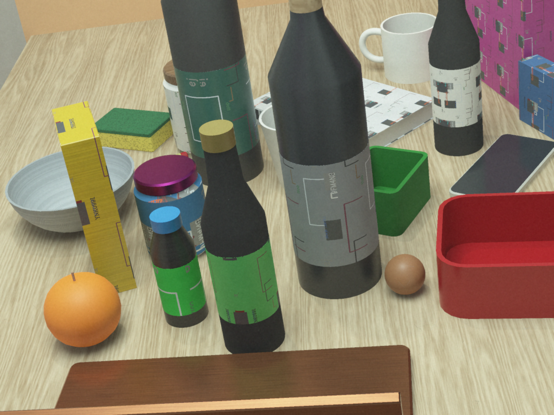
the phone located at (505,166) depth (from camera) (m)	1.219
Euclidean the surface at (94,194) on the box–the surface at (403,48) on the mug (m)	0.572
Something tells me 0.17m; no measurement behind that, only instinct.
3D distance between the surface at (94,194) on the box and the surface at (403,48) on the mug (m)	0.572
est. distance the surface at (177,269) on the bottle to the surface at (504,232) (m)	0.346
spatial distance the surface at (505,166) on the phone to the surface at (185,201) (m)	0.383
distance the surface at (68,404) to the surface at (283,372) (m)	0.199
